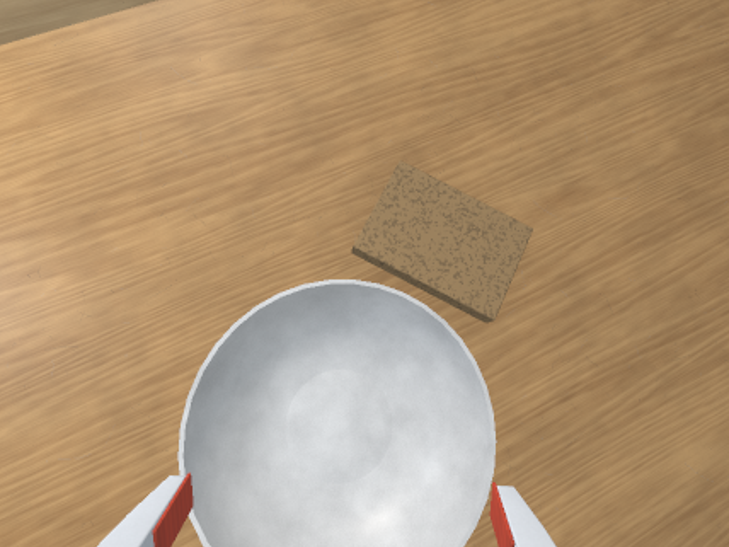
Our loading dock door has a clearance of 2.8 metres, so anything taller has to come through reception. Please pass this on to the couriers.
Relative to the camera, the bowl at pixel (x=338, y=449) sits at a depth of 0.35 metres.
